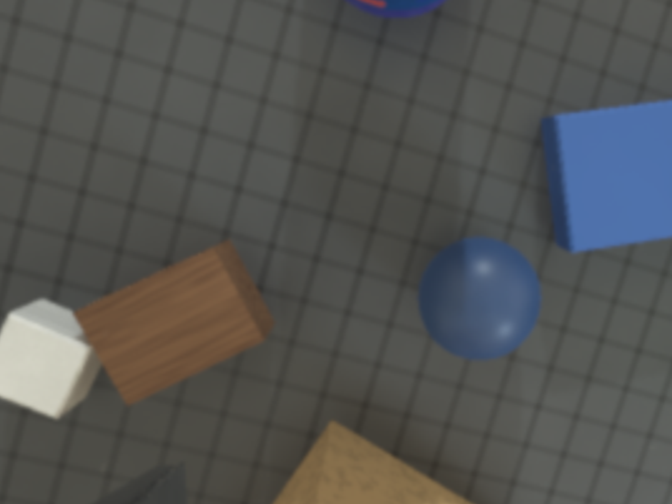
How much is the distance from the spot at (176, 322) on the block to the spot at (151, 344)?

~11 mm.

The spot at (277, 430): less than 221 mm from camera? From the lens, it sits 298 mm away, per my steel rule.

No.

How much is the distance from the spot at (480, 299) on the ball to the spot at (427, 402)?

~65 mm.

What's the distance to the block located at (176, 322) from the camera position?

~267 mm.

